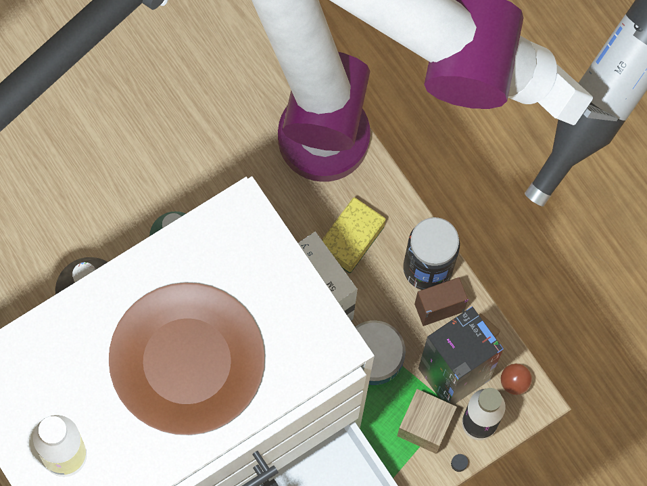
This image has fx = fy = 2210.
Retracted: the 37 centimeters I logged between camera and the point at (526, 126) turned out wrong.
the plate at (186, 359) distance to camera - 257 centimeters
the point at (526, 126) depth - 412 centimeters
